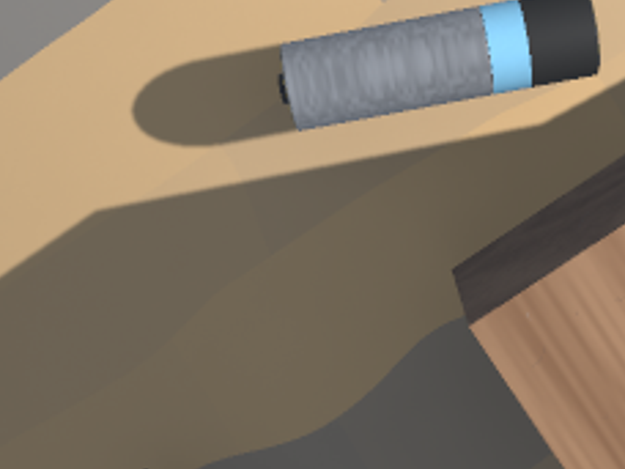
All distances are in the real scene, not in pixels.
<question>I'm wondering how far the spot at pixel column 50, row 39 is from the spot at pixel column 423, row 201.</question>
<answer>Roughly 68 mm</answer>
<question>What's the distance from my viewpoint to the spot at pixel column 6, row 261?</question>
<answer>Roughly 225 mm</answer>
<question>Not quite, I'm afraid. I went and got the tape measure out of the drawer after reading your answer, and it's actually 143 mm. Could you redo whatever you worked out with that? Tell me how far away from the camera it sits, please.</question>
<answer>143 mm</answer>
